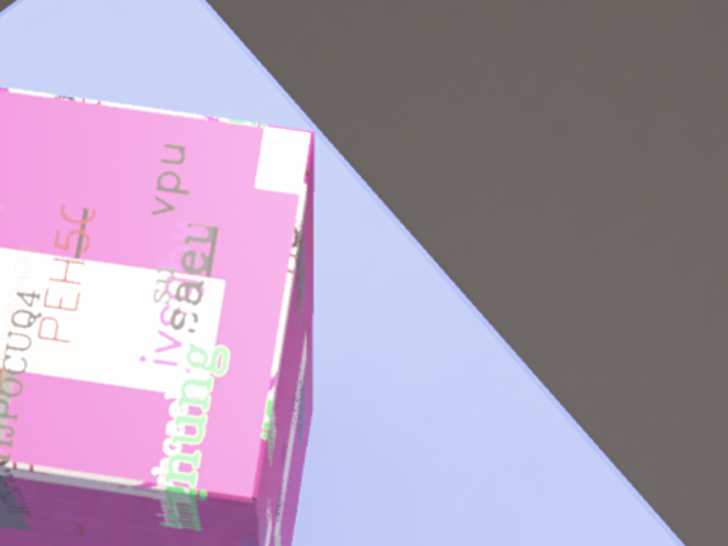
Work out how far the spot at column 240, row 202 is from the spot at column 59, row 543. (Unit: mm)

95

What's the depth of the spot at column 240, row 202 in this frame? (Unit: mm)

515

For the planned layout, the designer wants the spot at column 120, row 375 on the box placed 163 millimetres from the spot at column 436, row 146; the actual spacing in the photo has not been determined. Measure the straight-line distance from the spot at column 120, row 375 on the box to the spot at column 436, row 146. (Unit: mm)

1016

